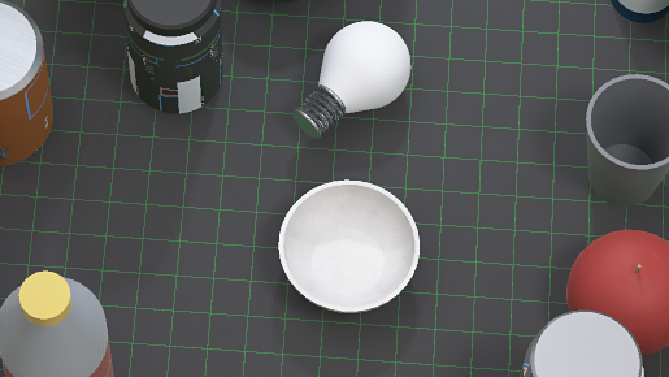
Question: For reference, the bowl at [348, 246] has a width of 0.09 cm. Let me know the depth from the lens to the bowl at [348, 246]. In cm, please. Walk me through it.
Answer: 0.09 cm can't be right, so I'll go by the picture.
Actual size ~ 9.0 cm
Edge pixels: (279, 247), (418, 247)
Size in the image = 418 - 279 = 139 px
Focal length ~ 2860 px
Depth = focal length * actual size / size in the image = 2860 * 9.0 / 139 = 185.2 cm
